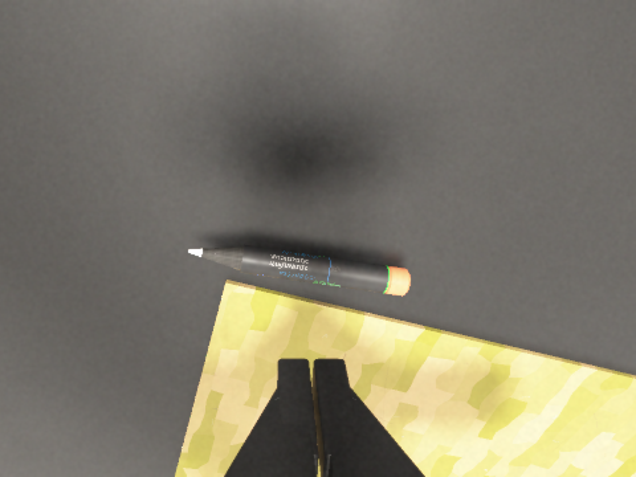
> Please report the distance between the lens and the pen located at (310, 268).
6.2 inches
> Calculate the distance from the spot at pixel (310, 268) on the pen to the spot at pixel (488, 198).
2.7 inches
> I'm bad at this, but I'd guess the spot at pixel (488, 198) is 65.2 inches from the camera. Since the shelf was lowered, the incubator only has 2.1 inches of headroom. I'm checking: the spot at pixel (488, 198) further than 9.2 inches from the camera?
no
